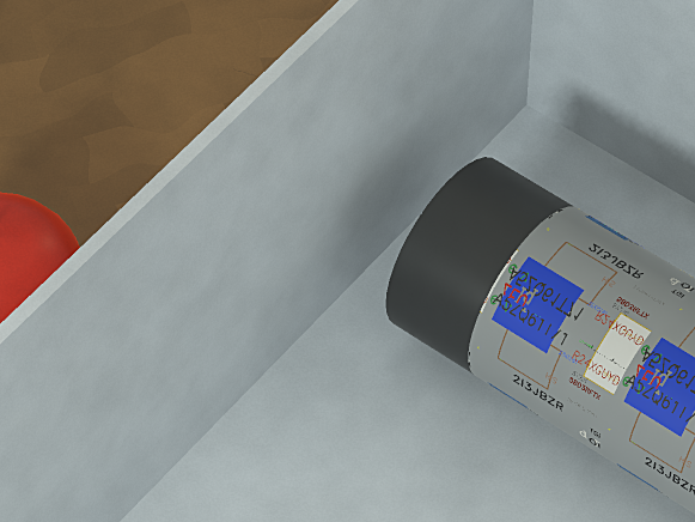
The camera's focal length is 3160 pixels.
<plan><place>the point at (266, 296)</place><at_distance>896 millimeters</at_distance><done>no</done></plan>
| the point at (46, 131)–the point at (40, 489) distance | 237 millimeters |
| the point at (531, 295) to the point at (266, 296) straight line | 104 millimeters |
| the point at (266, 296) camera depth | 1215 millimeters |
